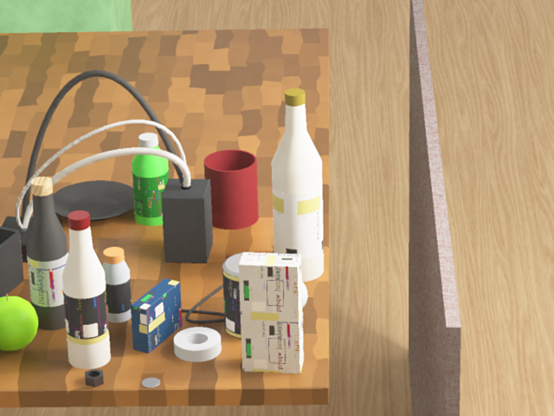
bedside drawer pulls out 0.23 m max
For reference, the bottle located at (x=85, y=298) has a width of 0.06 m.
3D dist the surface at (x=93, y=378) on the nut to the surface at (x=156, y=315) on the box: 0.15 m
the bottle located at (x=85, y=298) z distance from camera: 2.9 m
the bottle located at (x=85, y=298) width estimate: 0.06 m
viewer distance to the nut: 2.9 m
